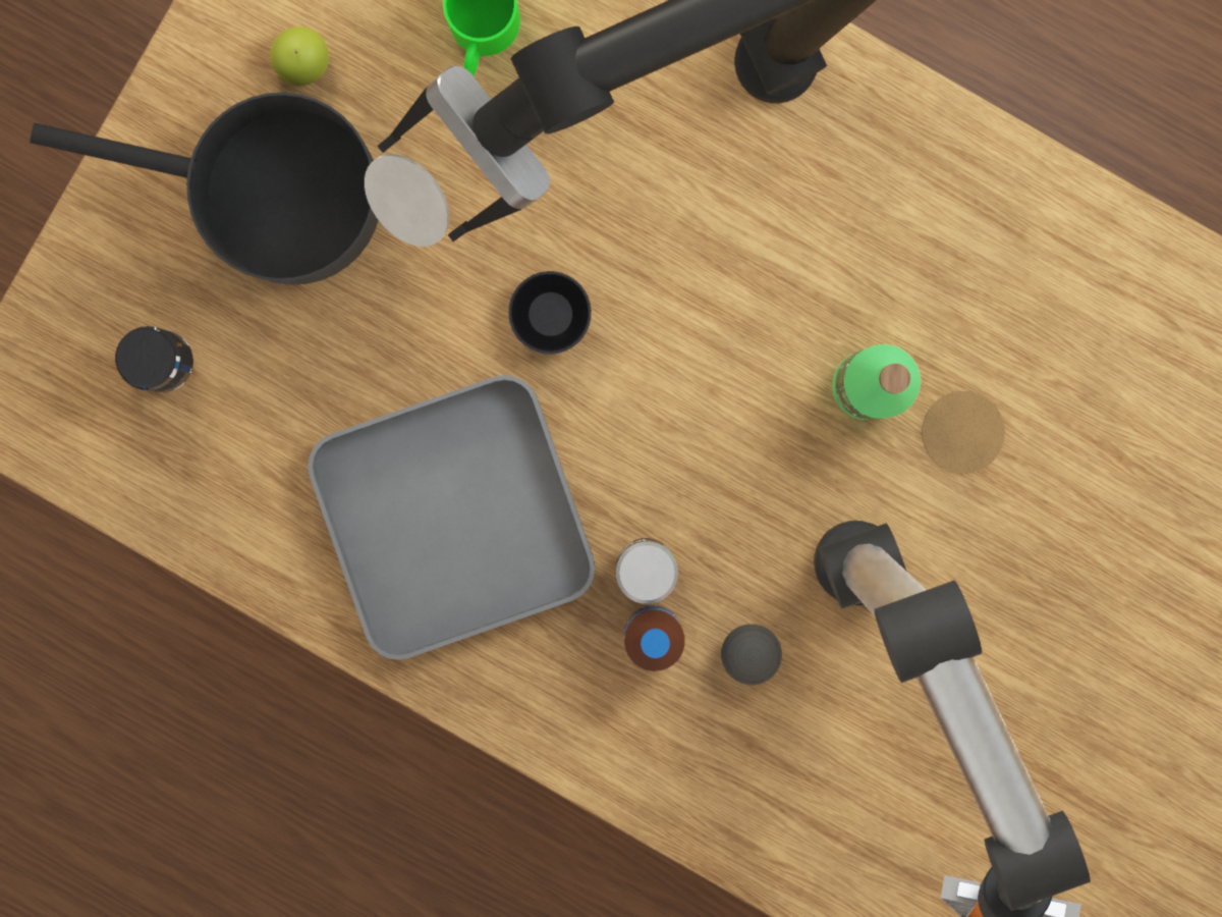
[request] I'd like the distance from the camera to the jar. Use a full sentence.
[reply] The jar sits 2.83 meters from the camera.
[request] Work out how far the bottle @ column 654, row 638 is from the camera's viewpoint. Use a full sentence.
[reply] The distance from the camera to the bottle @ column 654, row 638 is 2.82 meters.
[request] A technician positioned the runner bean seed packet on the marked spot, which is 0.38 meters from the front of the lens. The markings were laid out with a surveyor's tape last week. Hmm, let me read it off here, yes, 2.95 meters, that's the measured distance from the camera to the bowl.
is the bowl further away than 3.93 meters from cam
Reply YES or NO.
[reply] NO
